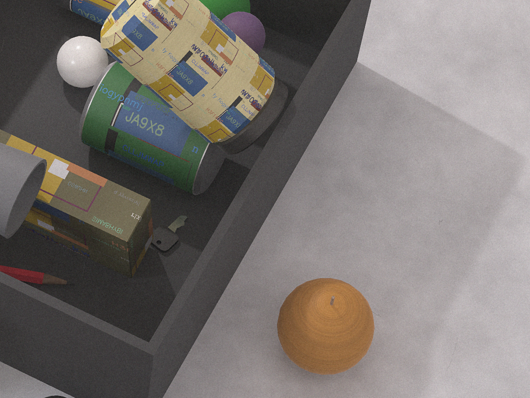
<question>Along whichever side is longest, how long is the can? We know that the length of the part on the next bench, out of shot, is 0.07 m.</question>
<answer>That's around 0.12 m.</answer>
